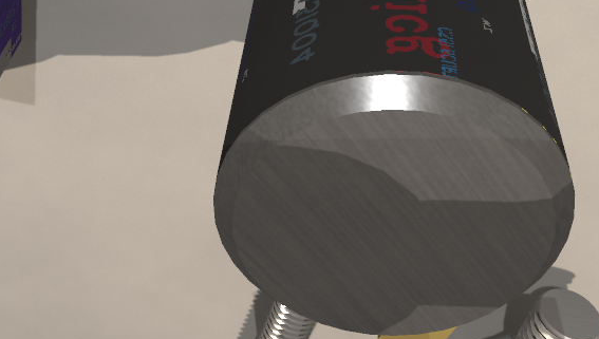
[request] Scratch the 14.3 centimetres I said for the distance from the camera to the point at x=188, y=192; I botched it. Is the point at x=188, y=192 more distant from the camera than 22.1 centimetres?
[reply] yep
